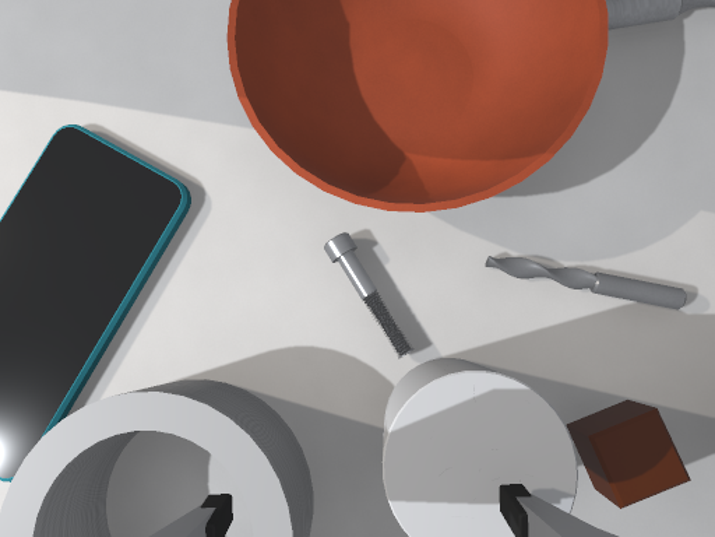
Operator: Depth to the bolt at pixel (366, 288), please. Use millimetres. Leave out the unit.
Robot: 222
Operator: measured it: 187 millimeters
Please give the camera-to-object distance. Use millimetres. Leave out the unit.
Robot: 187
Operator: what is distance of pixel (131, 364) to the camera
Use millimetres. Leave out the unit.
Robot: 197
